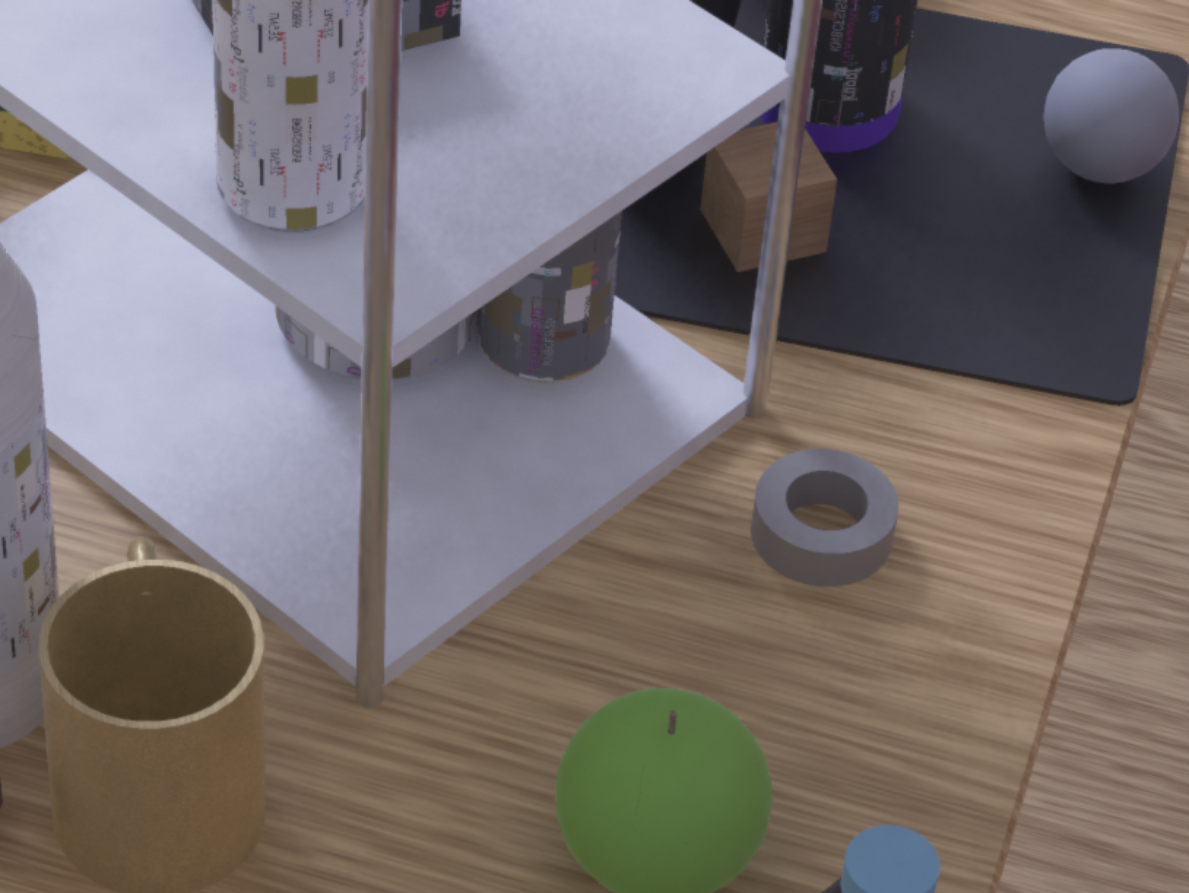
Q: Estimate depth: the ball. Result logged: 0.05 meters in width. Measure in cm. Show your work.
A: Physical span = 5.0 cm (your figure)
Opposite edges: (1045, 115), (1178, 115)
Apparent span = 1178 − 1045 = 133 px
Focal length ≈ 3590 px
Distance = focal length × physical span ÷ apparent span = 3590 × 5.0 ÷ 133 = 135.0 cm
